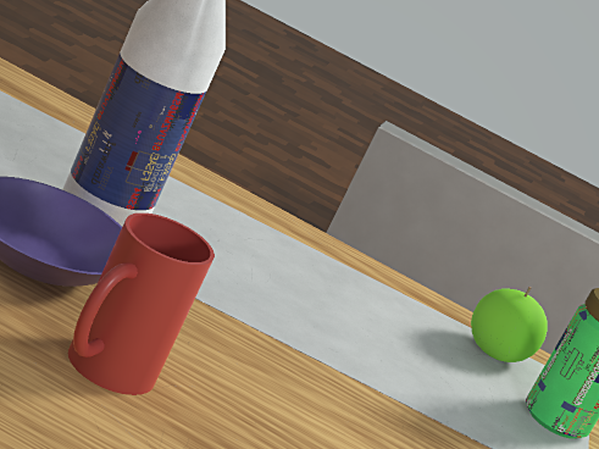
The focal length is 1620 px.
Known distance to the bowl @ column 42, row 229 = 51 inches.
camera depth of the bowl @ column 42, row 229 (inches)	51
